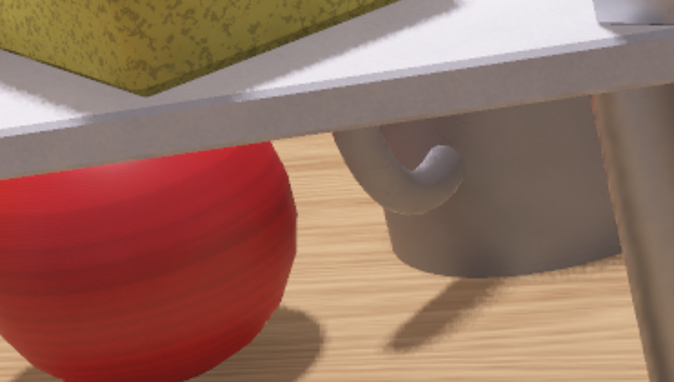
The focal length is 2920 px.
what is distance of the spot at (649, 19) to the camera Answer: 41.2 cm
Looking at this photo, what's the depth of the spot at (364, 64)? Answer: 42.7 cm
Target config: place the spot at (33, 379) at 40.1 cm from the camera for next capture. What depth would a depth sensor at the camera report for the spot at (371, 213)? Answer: 72.7 cm
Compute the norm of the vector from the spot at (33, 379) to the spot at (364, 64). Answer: 26.3 cm
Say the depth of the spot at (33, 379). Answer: 67.2 cm
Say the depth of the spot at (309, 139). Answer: 79.5 cm
